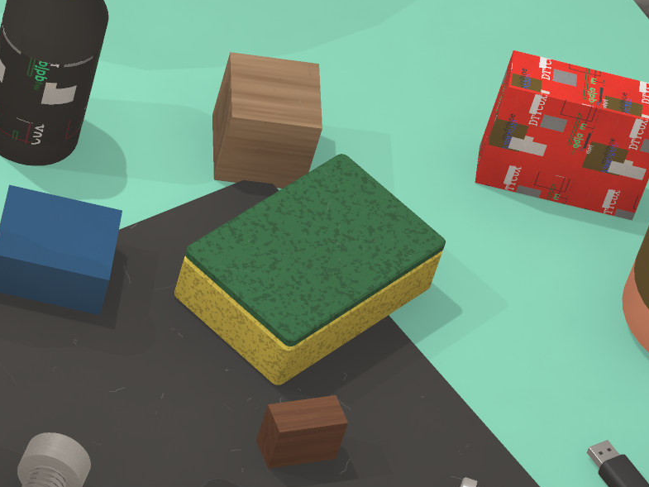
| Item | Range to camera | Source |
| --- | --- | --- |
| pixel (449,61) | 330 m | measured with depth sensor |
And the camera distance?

330 m can't be right. It looks like about 2.22 m.

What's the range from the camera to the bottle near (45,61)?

approximately 2.05 m

